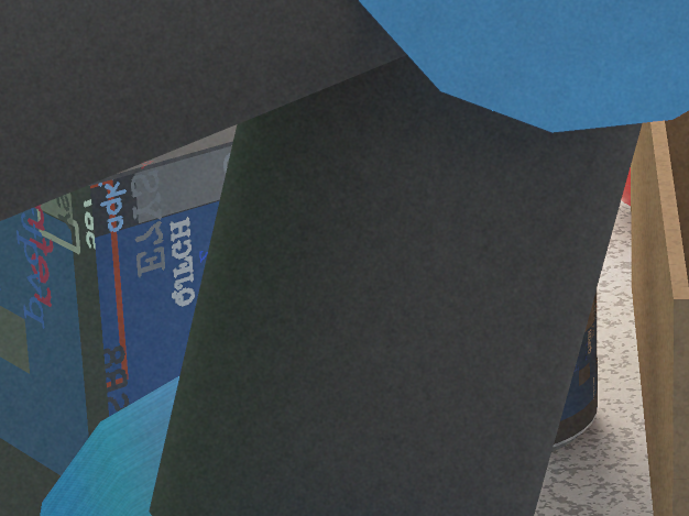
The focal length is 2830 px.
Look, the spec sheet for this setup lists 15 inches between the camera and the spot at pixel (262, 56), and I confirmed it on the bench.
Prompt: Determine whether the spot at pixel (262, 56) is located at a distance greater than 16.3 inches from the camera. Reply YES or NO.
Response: NO

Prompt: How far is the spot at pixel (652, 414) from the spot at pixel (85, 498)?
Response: approximately 9.2 inches

